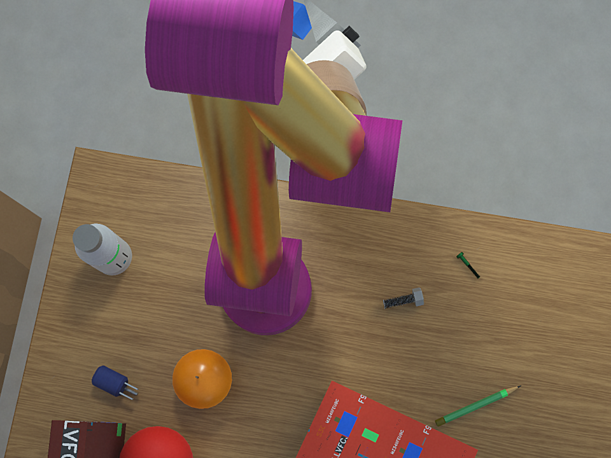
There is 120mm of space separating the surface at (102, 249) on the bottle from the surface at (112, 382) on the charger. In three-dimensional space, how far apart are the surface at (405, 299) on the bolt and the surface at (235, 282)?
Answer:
184mm.
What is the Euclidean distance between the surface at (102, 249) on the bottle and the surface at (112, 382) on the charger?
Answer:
120mm.
